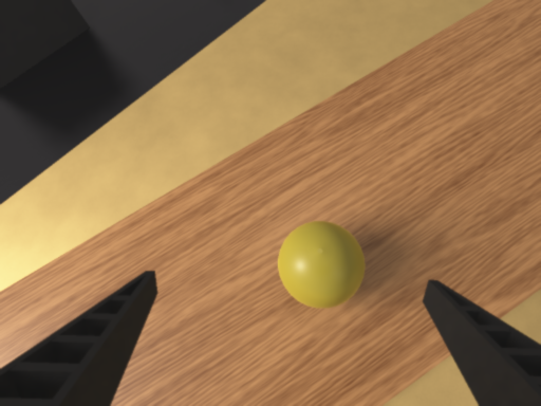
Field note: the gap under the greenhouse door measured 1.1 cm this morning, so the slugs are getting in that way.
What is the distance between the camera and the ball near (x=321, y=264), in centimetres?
Roughly 18.1 cm from the viewpoint.
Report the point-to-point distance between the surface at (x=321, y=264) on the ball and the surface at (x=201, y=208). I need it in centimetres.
The distance is about 13.3 cm.
